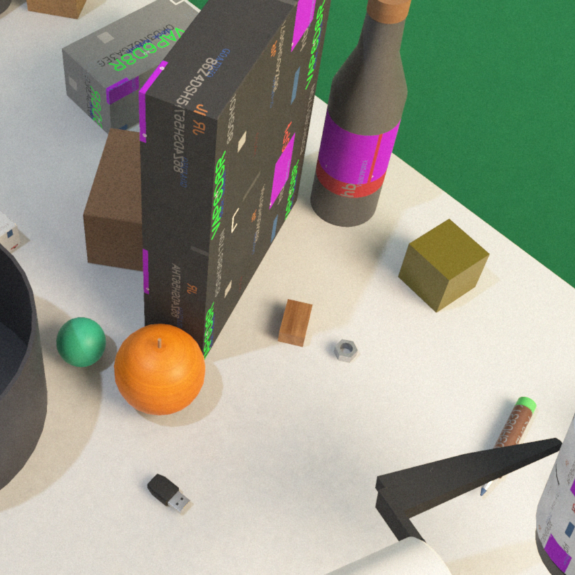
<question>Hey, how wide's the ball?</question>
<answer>3.8 cm</answer>
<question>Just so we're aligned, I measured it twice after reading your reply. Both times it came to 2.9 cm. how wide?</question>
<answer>2.9 cm</answer>
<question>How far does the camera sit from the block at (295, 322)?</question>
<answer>60.5 cm</answer>
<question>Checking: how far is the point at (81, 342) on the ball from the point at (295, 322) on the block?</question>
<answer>13.3 cm</answer>
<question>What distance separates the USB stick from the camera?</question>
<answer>54.4 cm</answer>
